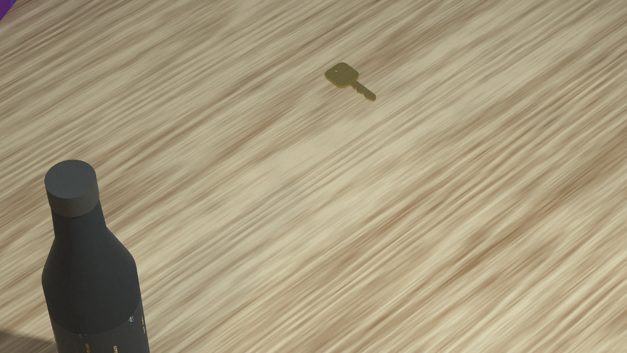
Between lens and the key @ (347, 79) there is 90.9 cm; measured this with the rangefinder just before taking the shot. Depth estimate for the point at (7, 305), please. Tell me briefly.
The range from the camera to the point at (7, 305) is 79.4 cm.
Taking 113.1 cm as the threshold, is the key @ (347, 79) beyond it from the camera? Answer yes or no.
no
